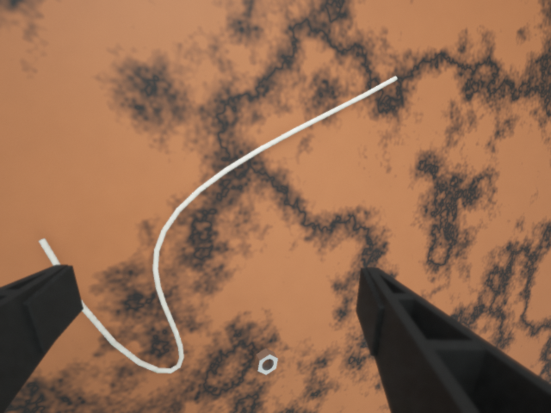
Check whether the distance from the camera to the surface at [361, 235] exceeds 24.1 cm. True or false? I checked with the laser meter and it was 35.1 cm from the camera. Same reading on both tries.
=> True.
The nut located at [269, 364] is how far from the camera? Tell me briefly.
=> It's 33.4 cm away.
